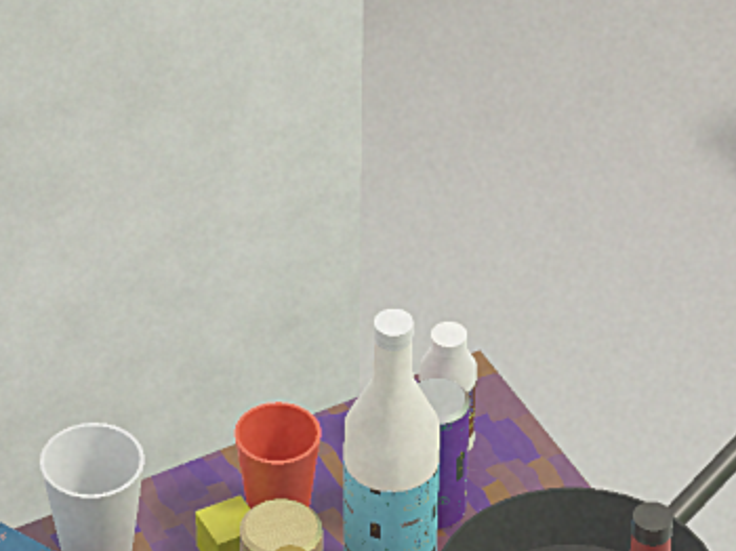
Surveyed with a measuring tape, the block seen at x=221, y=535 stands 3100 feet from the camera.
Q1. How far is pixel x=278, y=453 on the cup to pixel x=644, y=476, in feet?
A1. Approximately 4 feet.

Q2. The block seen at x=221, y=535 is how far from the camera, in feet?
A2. 3100 feet can't be right. It looks like about 11 feet.

